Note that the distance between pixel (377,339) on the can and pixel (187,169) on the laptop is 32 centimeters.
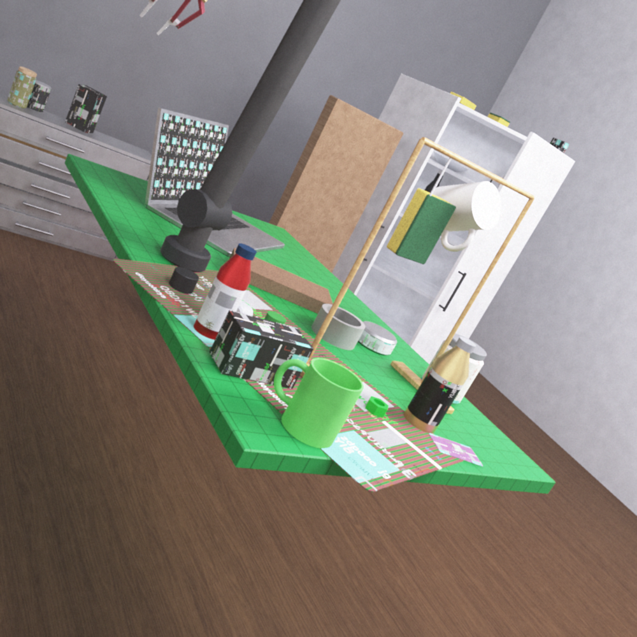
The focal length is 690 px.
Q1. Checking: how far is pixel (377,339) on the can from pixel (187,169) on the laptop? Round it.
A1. 32 centimeters

